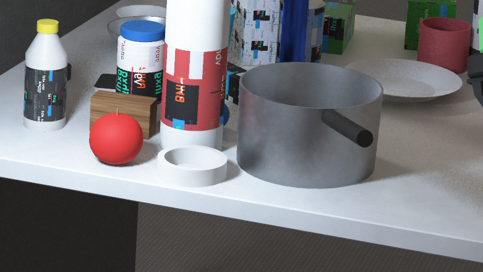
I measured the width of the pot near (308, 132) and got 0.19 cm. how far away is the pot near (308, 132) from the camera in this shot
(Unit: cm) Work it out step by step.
0.19 cm can't be right, so I'll go by the picture.
Actual span ≈ 19.2 cm
Endpoints: (238, 120), (378, 130)
Span in the image = √((378 - 238)² + (130 - 120)²) = 140 px
Focal length ≈ 1640 px
Depth = focal length × actual span / span in the image = 1640 × 19.2 / 140 = 224.9 cm
